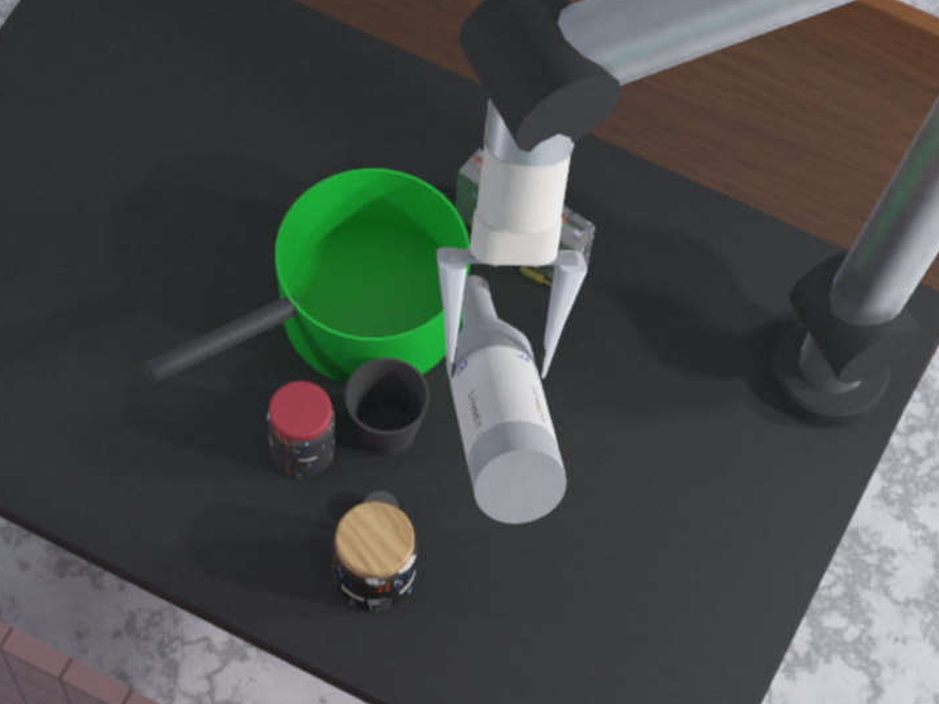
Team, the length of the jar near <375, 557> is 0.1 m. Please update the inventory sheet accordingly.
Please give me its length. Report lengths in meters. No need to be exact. 0.1 m.
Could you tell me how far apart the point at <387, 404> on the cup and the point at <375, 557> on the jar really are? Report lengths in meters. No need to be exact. It comes to 0.2 m.
